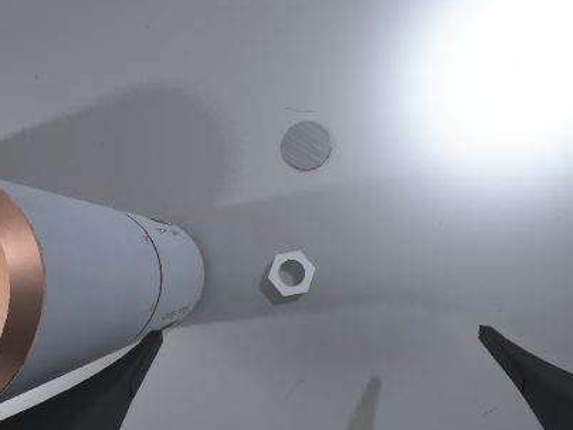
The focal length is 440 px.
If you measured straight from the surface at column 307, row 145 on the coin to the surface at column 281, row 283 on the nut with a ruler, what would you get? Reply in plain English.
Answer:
About 6.8 cm, straight-line.
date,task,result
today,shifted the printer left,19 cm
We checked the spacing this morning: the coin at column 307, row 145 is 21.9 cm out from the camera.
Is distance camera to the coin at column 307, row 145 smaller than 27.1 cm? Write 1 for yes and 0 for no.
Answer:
1
